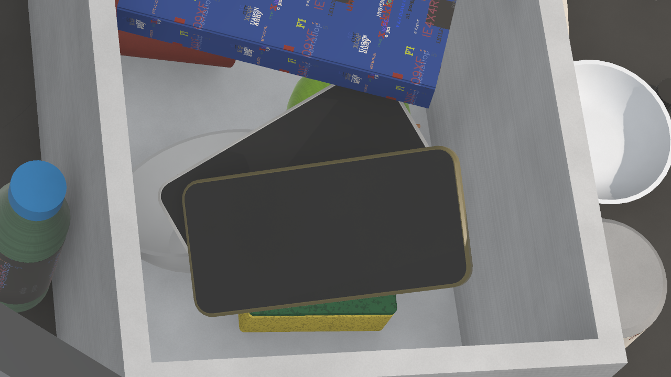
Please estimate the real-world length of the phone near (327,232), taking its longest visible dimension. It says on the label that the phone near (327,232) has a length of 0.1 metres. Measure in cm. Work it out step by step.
Real span = 10.0 cm (as stated)
Answer: 10.0 cm
